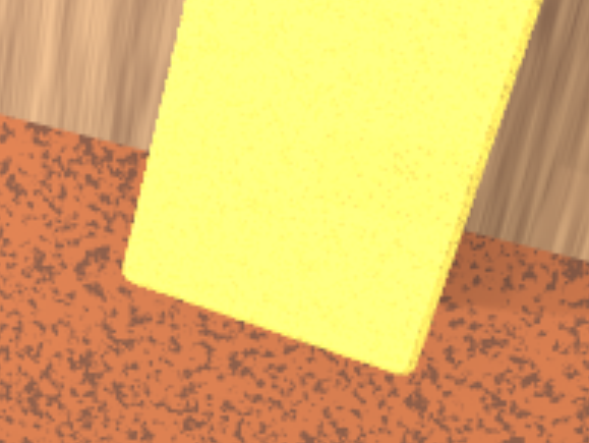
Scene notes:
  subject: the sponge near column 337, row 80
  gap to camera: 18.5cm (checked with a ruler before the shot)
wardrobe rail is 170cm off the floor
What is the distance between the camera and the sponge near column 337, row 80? The depth of the sponge near column 337, row 80 is 18.5cm.
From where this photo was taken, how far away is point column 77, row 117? The distance from the camera to point column 77, row 117 is 23cm.
